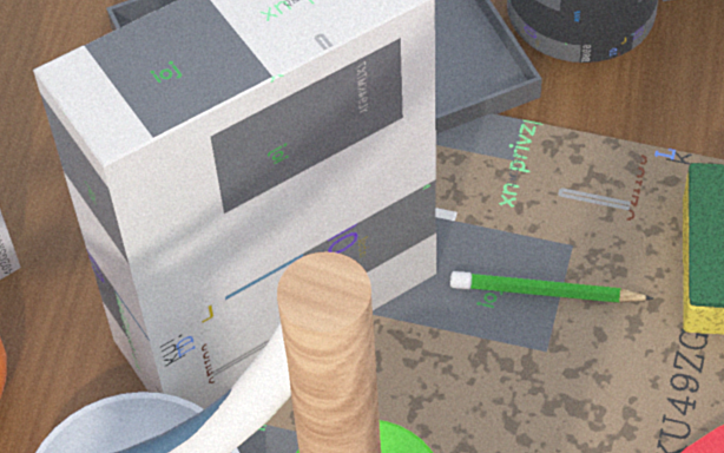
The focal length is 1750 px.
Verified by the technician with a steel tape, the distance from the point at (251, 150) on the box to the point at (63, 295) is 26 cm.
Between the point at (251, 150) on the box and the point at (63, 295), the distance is 26 cm.
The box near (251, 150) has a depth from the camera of 88 cm.
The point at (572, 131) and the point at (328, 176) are 26 cm apart.
